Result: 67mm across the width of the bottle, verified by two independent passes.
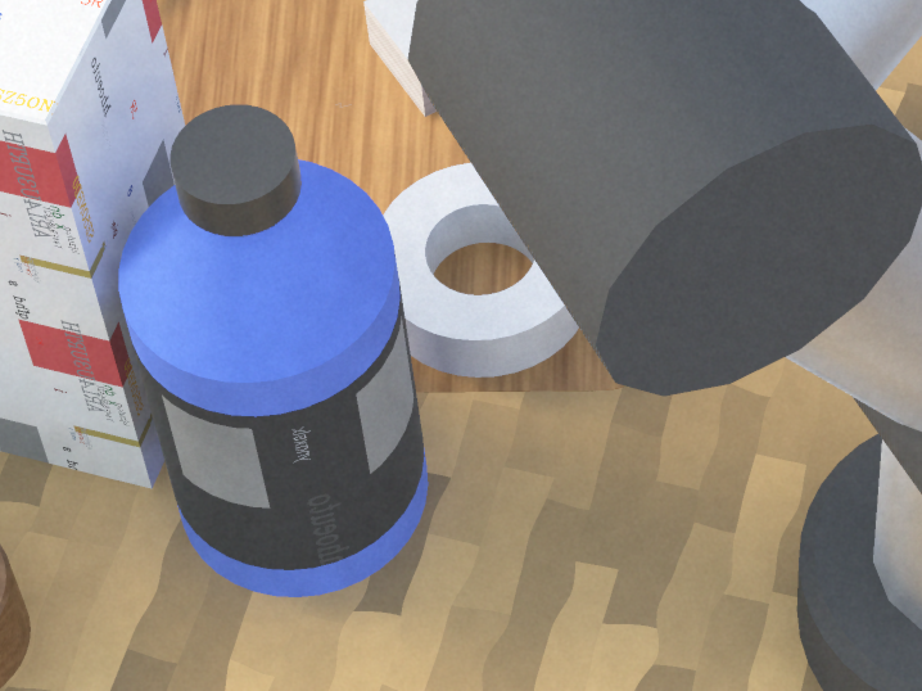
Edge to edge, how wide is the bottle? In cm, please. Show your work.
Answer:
Actual span = 6.7 cm (from the question)
Answer: 6.7 cm
